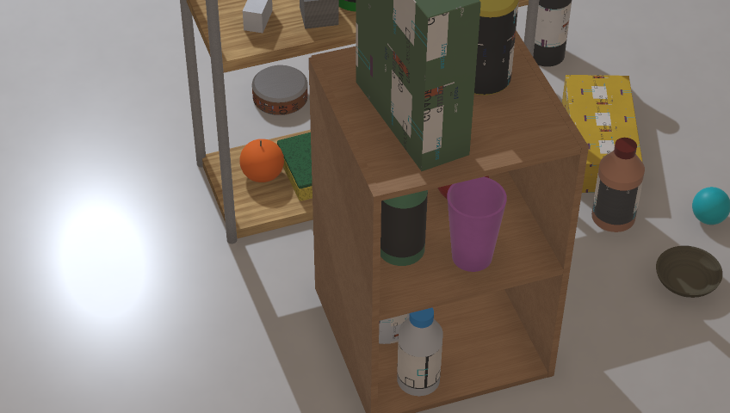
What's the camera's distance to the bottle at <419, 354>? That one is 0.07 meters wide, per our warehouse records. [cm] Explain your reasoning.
True size = 7.0 cm, as given
Edge pixels: (398, 350), (441, 352)
Size in the image = sqrt((441 - 398)**2 + (352 - 350)**2) = 43 px
Focal length ~ 1530 px
Depth = focal length * true size / size in the image = 1530 * 7.0 / 43 = 249.1 cm
